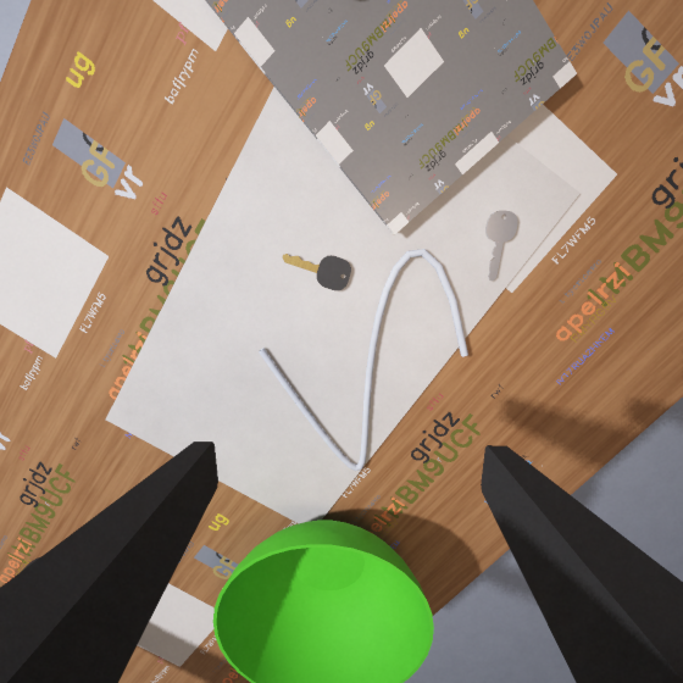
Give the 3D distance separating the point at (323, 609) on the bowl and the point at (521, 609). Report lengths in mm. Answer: 1208
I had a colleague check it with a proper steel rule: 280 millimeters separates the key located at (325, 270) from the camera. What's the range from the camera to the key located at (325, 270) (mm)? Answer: 280
